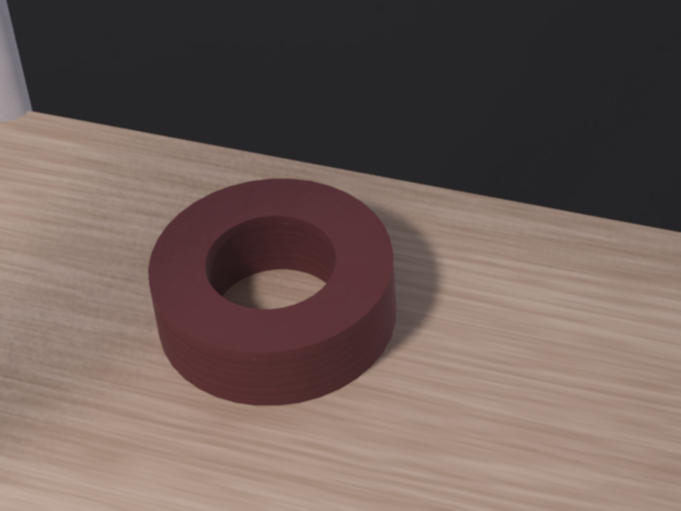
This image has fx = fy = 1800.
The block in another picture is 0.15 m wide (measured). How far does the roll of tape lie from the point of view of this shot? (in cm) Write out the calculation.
Physical size ≈ 5.8 cm
Edge pixels: (153, 307), (394, 277)
Size in pixels = √((394 − 153)² + (307 − 277)²) = 243 px
Distance = focal length × physical size / size in pixels = 1800 × 5.8 / 243 = 43.0 cm
